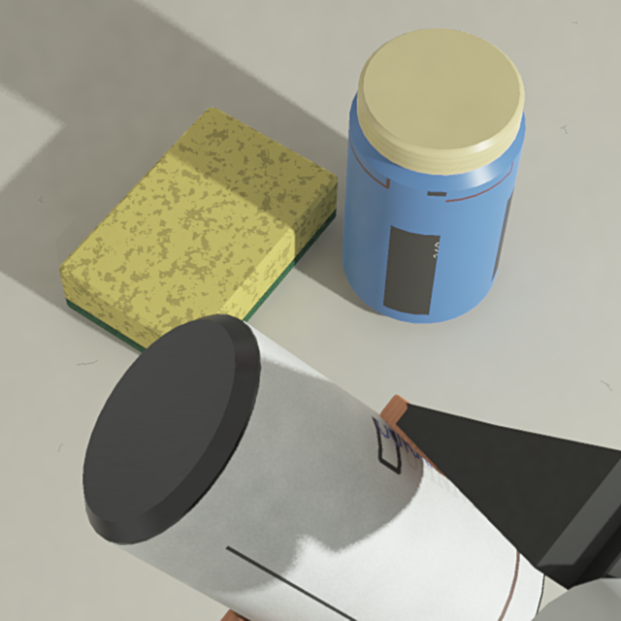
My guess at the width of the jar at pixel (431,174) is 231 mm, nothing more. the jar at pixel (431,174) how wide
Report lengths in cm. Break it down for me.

Depth ≈ 62.0 cm
Endpoints: (348, 159), (512, 192)
Apparent size = sqrt((512 - 348)^2 + (192 - 159)^2) = 167 px
Focal length ≈ 1570 px
Actual size = depth * apparent size / focal length = 62.0 * 167 / 1570 = 6.6 cm
